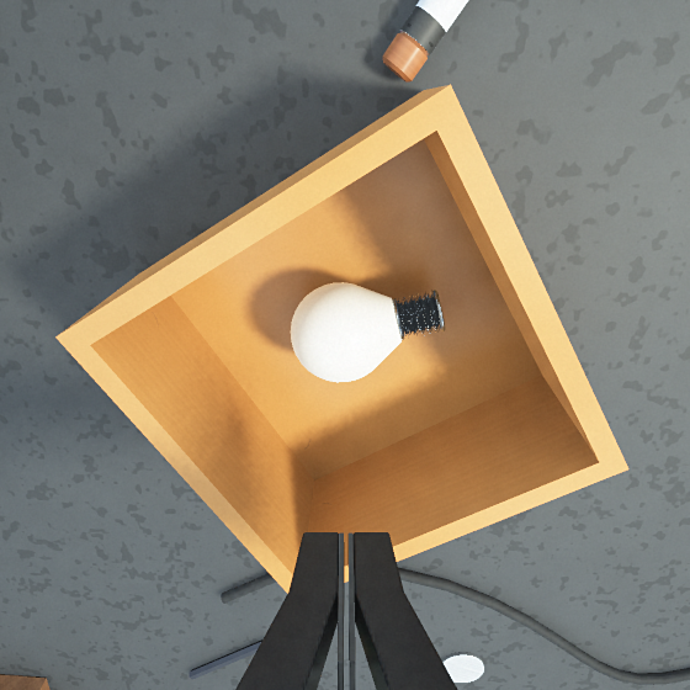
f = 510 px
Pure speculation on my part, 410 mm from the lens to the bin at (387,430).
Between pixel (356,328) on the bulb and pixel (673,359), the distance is 121 mm.
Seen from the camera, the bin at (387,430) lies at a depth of 199 mm.
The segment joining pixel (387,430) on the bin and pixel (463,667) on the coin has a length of 150 mm.
